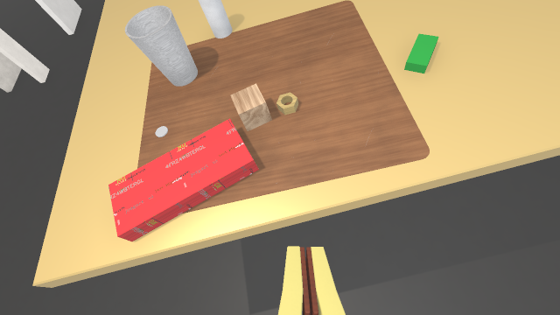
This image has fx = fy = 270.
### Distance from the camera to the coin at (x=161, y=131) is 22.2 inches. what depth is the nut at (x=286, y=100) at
Approximately 21 inches.

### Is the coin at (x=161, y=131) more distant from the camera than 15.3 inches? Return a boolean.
True

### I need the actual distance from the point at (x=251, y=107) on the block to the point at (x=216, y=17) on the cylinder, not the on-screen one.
Approximately 11.8 inches.

